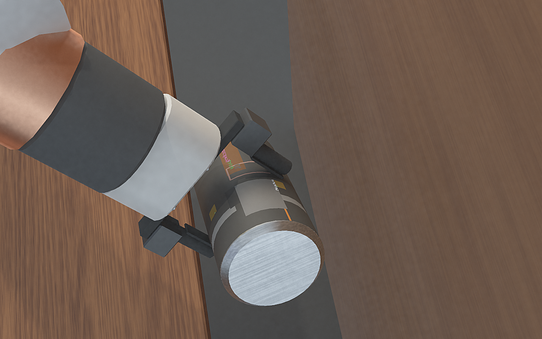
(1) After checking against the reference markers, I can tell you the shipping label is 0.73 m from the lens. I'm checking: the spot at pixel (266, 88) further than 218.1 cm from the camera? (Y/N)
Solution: N
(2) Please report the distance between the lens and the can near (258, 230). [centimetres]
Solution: around 39.7 cm
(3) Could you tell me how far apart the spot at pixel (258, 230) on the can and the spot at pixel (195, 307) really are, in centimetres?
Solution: around 20.3 cm
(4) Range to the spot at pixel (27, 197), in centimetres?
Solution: around 62.8 cm
